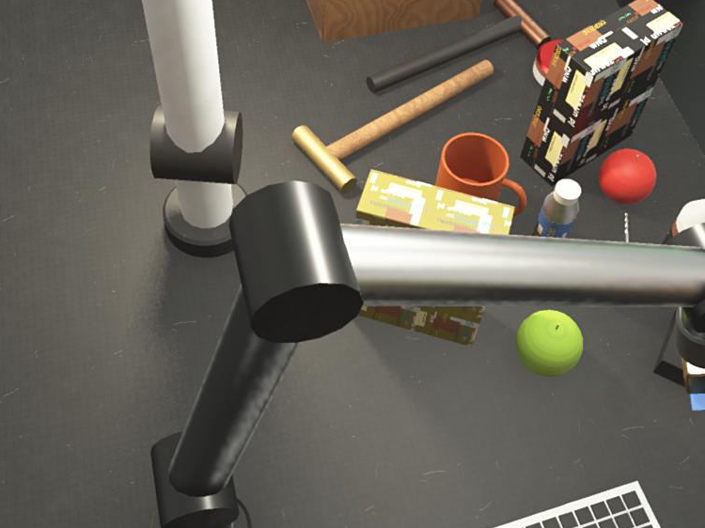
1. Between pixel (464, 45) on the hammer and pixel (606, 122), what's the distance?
0.262 m
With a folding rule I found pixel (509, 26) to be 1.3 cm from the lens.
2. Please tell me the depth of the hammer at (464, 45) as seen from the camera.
1.308 m
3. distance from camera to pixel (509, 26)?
It looks closer to 1.335 m, so I'd double-check that 1.3 cm.
